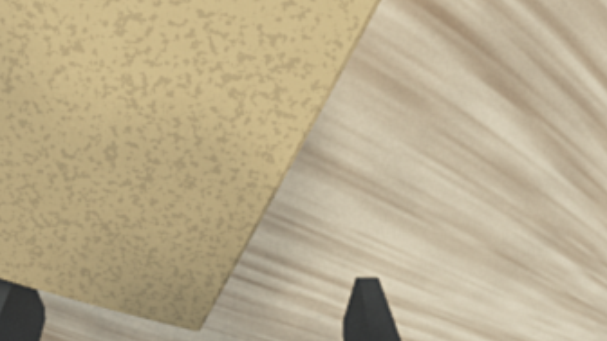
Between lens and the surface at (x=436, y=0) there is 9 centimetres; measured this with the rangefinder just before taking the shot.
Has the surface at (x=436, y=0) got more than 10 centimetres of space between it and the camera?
No.
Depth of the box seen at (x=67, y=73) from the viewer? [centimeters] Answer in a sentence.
Measured from the camera, the box seen at (x=67, y=73) is 4.2 centimetres away.
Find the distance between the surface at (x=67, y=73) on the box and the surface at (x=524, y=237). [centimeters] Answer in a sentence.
The segment joining the surface at (x=67, y=73) on the box and the surface at (x=524, y=237) has a length of 12.4 centimetres.
